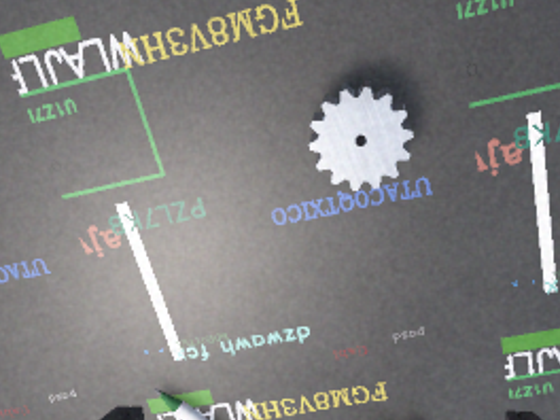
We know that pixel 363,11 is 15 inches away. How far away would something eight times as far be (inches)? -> 120 inches
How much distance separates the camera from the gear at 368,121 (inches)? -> ~15 inches
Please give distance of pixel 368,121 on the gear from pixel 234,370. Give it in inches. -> ~8 inches
